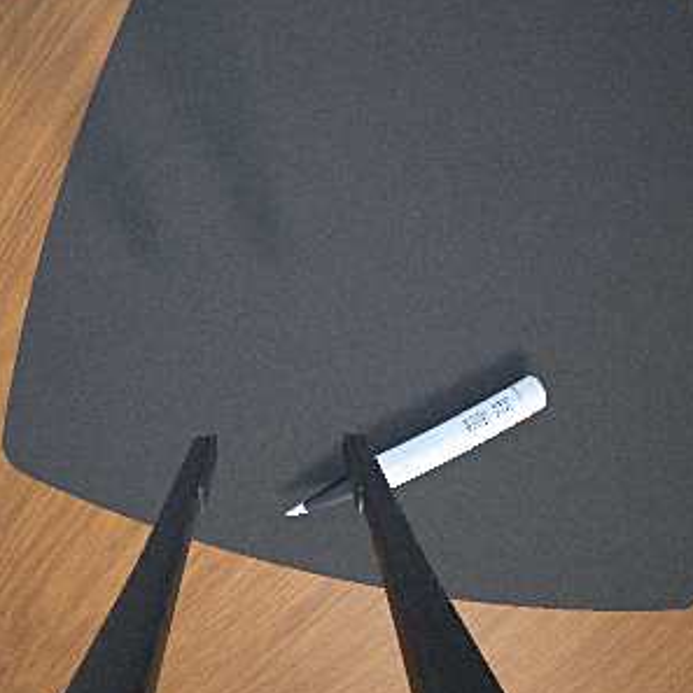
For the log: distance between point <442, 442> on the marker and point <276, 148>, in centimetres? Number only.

10.7

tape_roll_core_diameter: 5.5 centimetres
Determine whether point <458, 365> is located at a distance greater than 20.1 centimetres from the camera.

no

